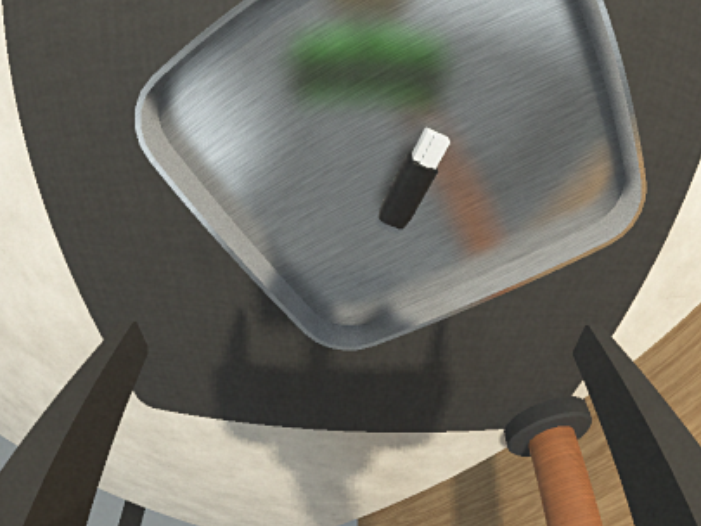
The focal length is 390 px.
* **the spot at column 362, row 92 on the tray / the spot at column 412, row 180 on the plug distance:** 4.6 cm.
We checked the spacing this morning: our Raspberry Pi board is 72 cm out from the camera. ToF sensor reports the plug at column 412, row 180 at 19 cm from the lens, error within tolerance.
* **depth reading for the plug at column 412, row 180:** 19 cm.
